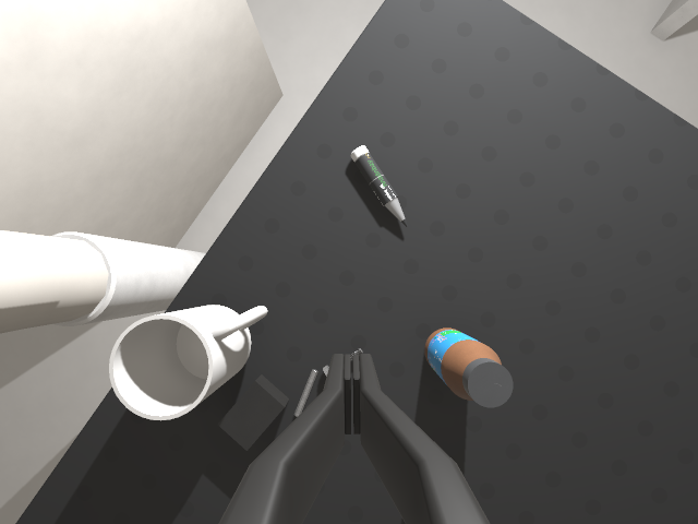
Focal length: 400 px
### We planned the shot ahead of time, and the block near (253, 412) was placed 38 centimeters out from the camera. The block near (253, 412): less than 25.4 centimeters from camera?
No

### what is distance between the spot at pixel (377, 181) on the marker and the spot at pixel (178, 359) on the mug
26.9 centimeters

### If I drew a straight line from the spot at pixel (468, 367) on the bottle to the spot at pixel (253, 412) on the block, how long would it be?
21.1 centimeters

